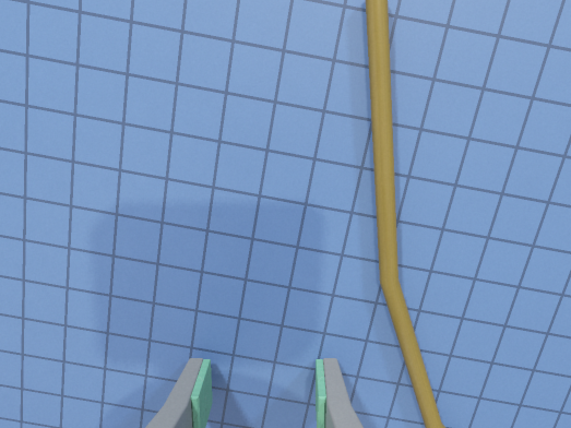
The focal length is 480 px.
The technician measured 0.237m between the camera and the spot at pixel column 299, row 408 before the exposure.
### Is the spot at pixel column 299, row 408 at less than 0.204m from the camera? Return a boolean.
false

